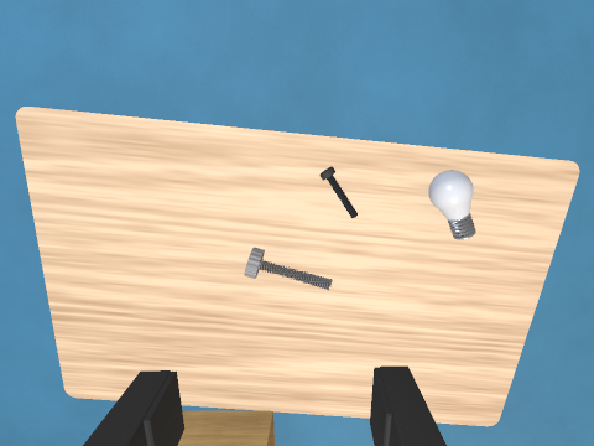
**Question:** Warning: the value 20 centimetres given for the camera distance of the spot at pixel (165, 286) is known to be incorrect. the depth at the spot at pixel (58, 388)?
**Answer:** Approximately 26.6 centimetres.

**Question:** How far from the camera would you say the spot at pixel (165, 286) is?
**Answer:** I'd estimate 23 centimetres.

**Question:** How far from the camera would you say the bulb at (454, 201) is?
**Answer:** About 17 centimetres from the camera.

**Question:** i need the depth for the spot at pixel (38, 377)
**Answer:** Approximately 26.4 centimetres.

